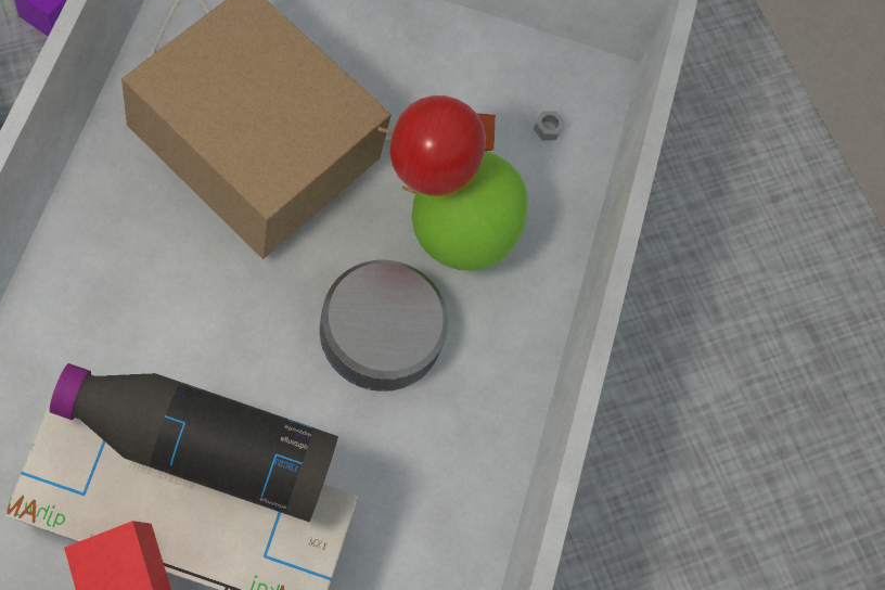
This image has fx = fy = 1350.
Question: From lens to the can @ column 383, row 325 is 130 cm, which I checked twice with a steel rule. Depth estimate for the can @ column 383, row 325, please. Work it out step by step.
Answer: Distance = 130.0 cm (as stated)
No estimate is needed, so the answer is 130.0 cm.
